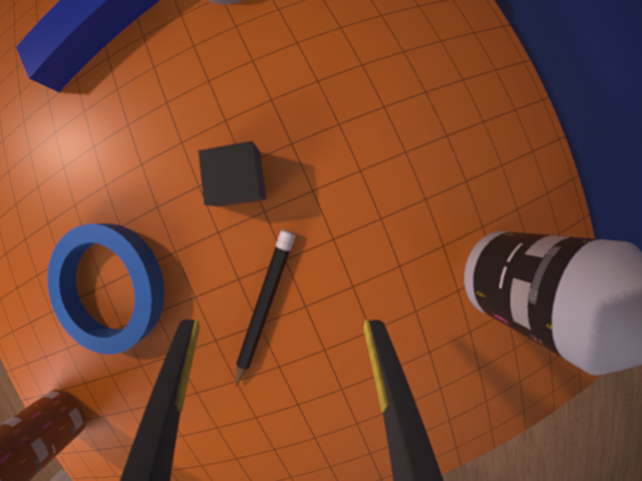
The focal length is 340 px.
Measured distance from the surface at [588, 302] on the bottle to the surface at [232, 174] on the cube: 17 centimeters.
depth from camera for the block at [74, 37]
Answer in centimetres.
15.5 centimeters.
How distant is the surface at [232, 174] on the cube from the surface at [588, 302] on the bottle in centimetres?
17 centimeters.
